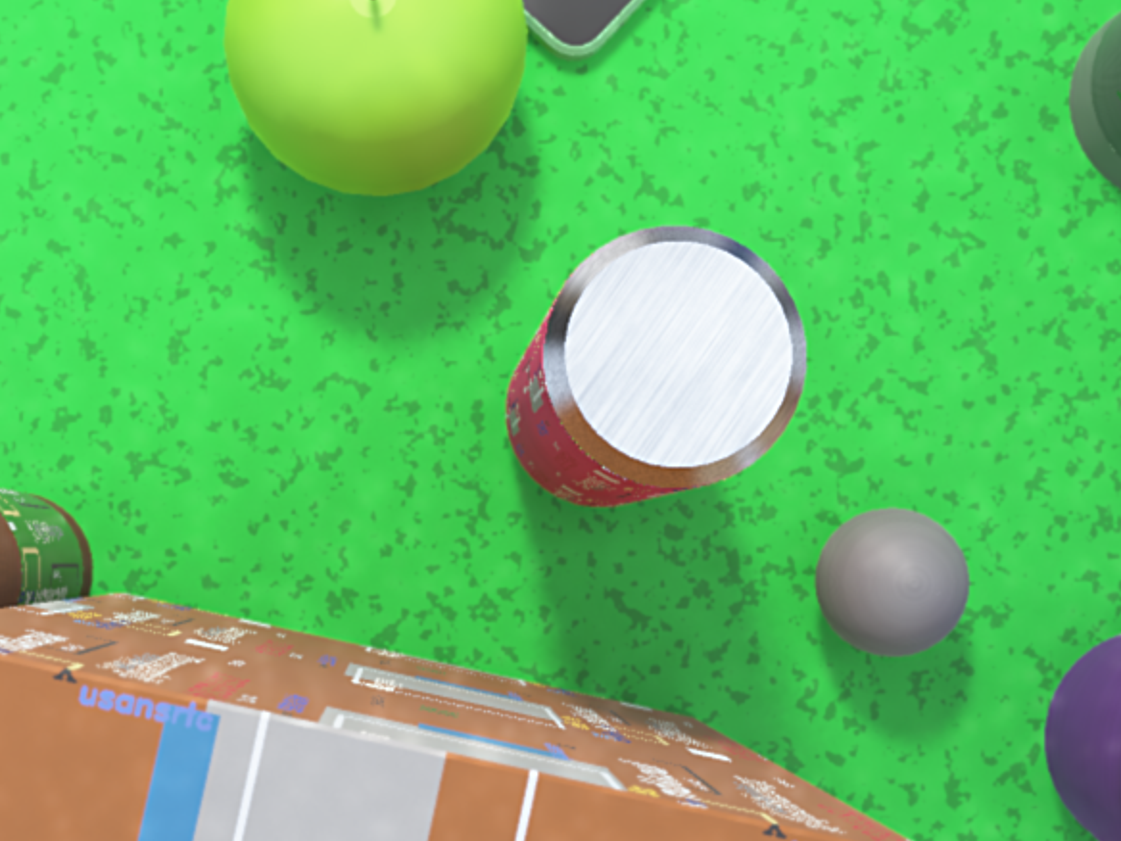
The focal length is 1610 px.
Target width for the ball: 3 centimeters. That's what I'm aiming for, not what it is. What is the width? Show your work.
Distance ≈ 42.0 cm
Edge pixels: (814, 582), (968, 582)
Size in the image = 968 − 814 = 154 px
Actual size = distance × size in the image / focal length = 42.0 × 154 / 1610 = 4.0 cm
